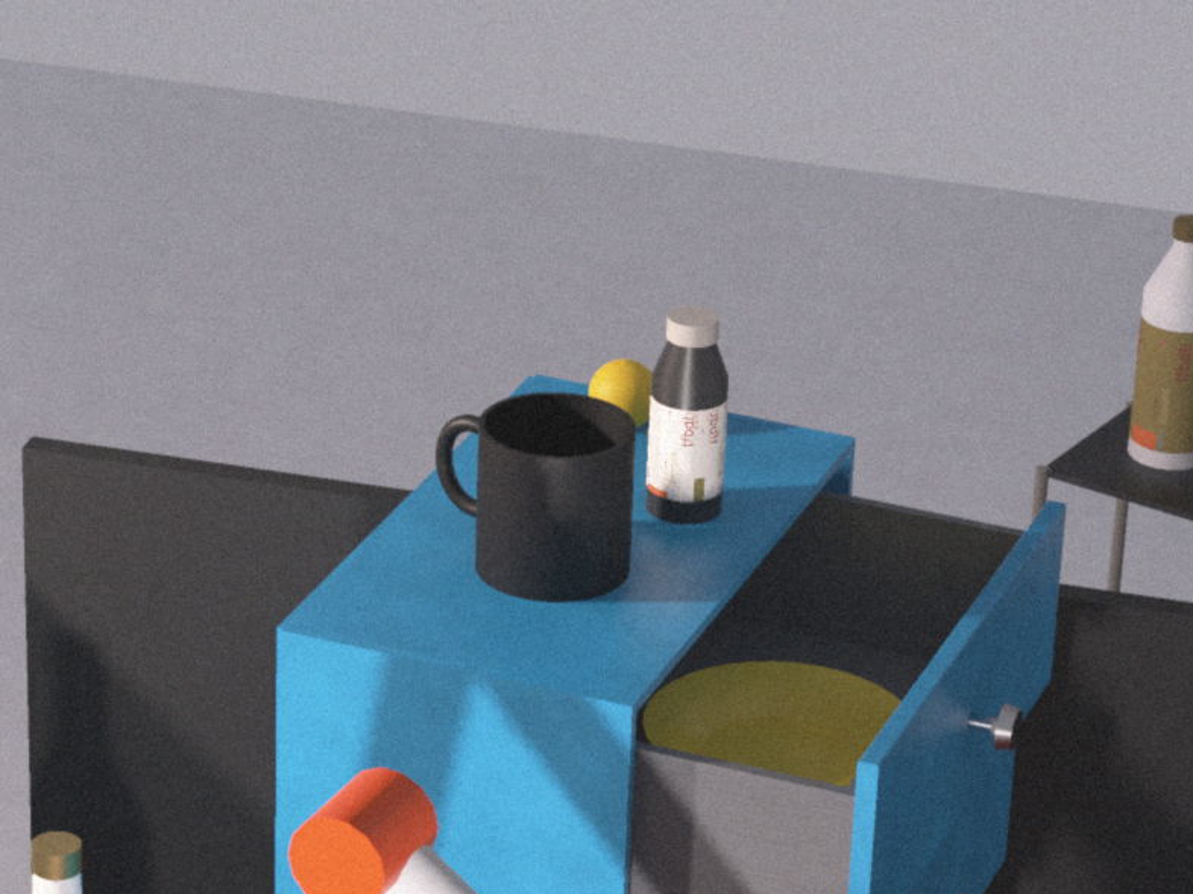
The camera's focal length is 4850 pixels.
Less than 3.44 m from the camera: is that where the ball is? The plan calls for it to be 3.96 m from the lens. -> Yes.
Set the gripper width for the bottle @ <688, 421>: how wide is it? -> 0.04 m, roughly.
